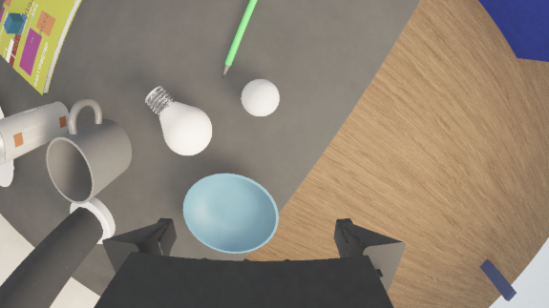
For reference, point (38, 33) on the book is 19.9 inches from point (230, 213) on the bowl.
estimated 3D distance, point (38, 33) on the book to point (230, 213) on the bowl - 19.9 inches
